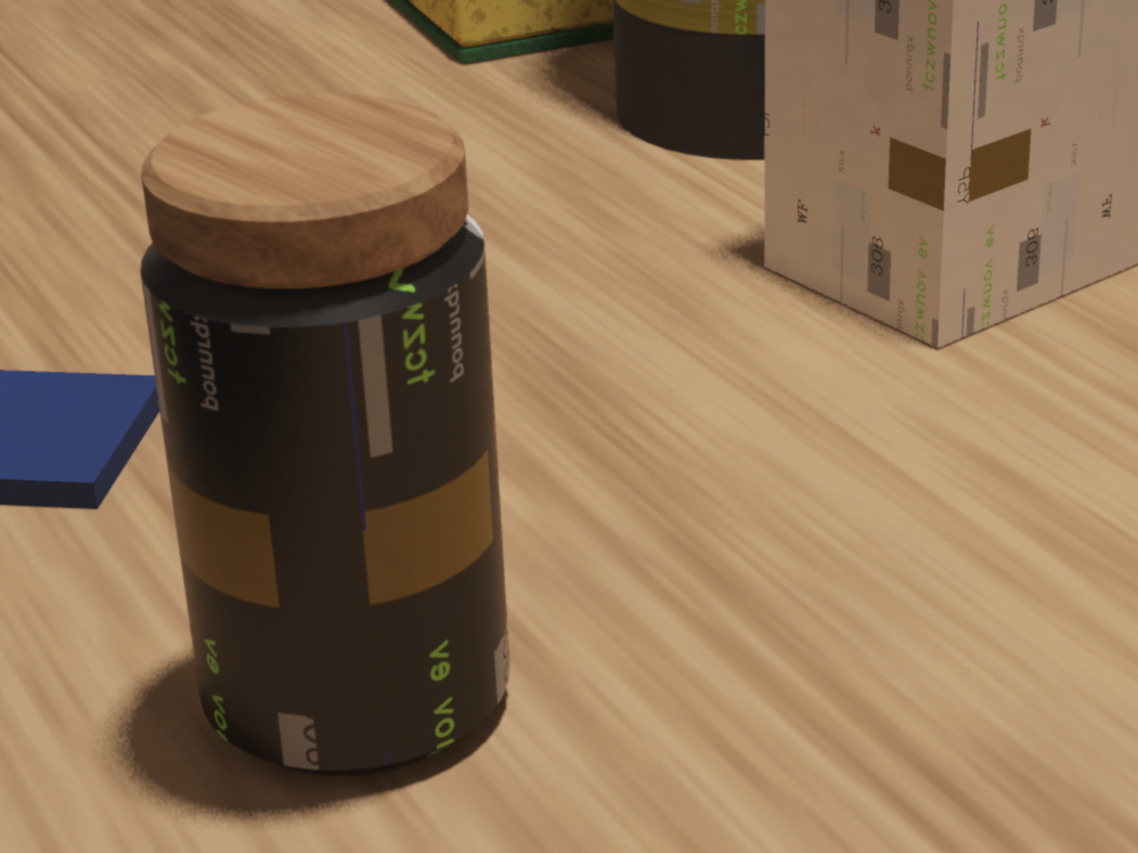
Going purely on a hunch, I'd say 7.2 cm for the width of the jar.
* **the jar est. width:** 5.9 cm
